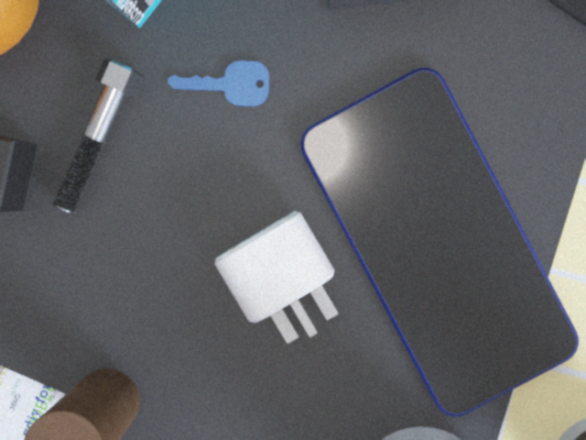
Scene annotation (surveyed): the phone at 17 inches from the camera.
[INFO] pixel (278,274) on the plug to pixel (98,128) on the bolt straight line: 4 inches
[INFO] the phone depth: 17 inches
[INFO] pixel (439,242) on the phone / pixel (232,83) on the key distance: 5 inches
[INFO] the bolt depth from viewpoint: 17 inches
